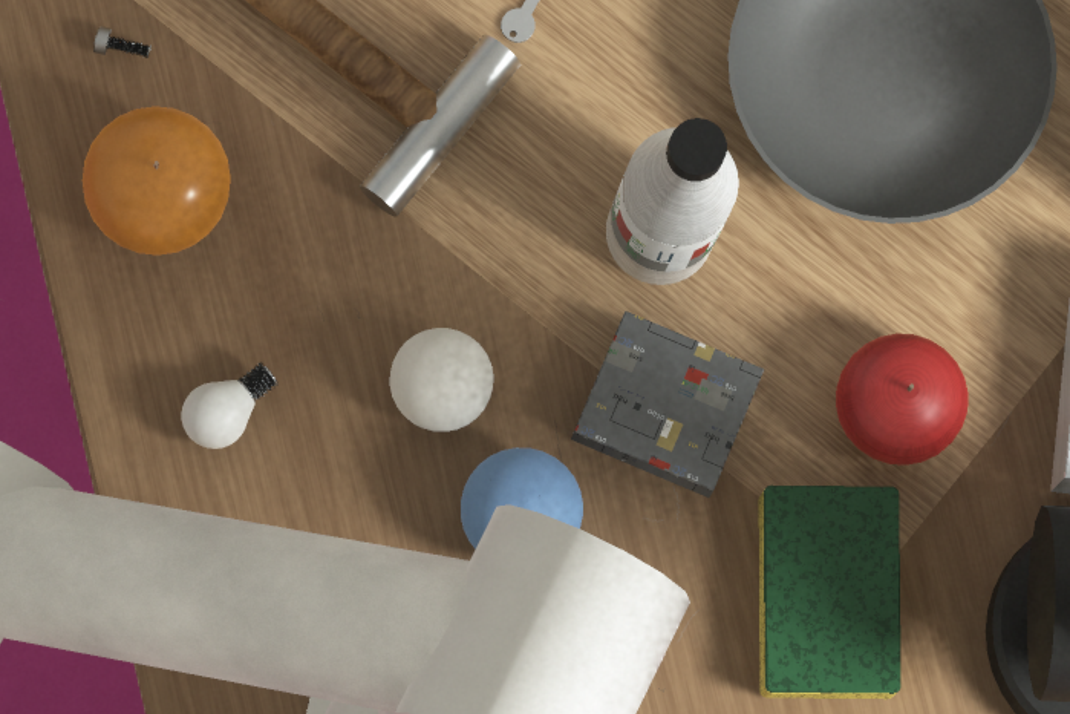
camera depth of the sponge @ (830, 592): 3.24 meters
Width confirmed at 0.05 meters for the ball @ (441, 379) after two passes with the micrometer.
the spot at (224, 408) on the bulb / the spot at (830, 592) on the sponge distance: 0.31 meters
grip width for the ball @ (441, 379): 0.05 meters
